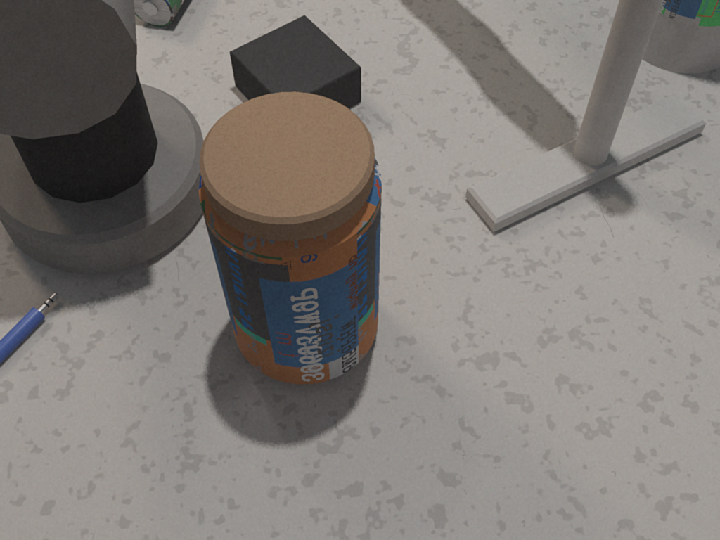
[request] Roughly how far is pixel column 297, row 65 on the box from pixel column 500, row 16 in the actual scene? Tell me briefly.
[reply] Just about 0.166 meters.
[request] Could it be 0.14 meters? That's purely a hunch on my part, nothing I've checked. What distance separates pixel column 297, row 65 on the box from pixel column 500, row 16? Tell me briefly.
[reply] About 0.166 meters apart.
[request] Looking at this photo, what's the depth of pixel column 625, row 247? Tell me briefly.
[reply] Maybe 0.491 meters.
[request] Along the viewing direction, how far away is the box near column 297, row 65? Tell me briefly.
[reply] The depth is 0.532 meters.
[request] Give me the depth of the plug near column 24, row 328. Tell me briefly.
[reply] 0.454 meters or so.
